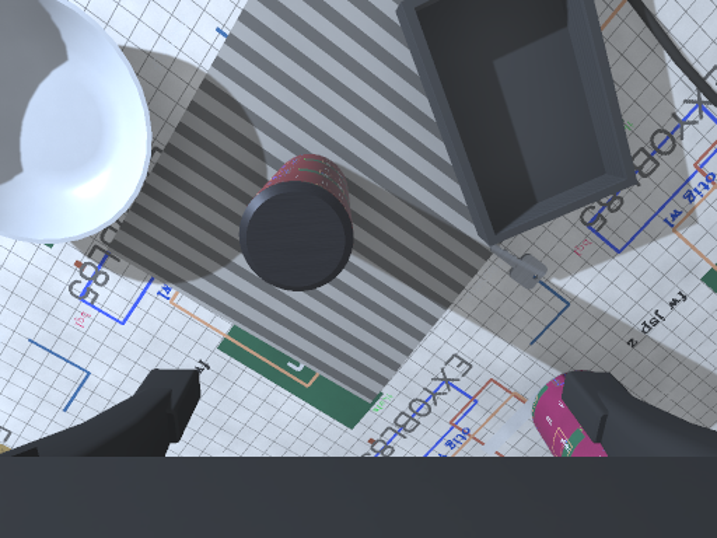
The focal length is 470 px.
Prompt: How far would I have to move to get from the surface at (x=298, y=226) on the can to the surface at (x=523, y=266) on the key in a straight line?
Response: They're about 21.7 cm apart.

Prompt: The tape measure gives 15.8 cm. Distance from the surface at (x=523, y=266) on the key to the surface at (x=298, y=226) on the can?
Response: I get 15.8 cm.

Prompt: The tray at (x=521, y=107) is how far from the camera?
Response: The camera is 23.8 cm from the tray at (x=521, y=107).

